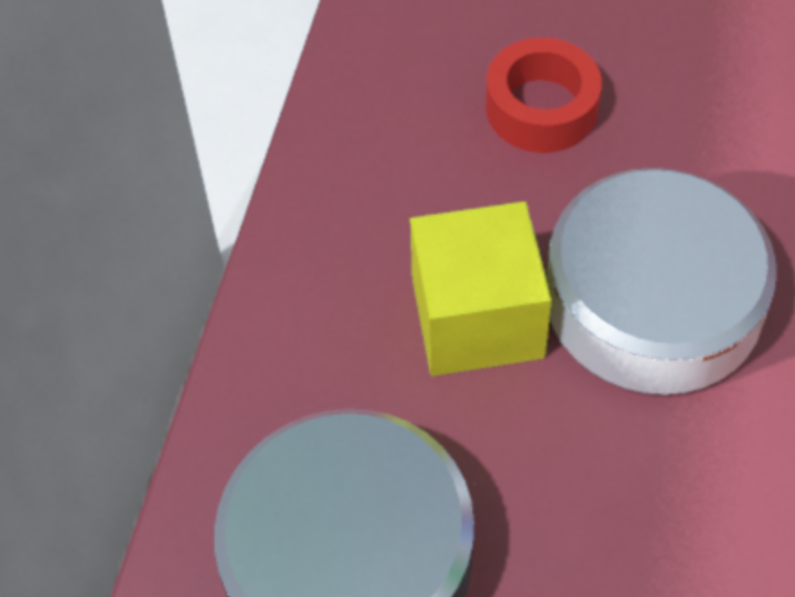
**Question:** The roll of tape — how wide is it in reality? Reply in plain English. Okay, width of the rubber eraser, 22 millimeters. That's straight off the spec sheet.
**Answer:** About 47 millimeters.

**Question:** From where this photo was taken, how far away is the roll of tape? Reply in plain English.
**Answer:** Approximately 615 millimeters.

